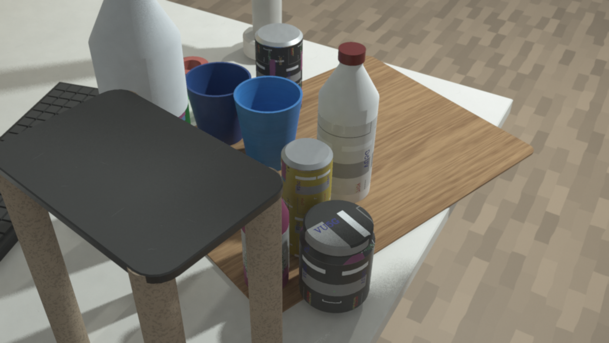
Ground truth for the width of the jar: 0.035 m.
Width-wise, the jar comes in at 0.035 m.
